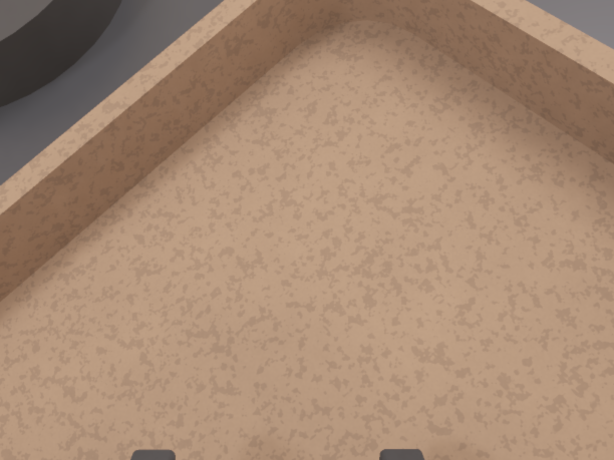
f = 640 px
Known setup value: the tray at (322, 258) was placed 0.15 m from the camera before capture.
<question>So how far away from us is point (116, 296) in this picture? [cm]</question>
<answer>Approx. 15.5 cm</answer>
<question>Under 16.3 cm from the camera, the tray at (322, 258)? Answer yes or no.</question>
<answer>Yes</answer>
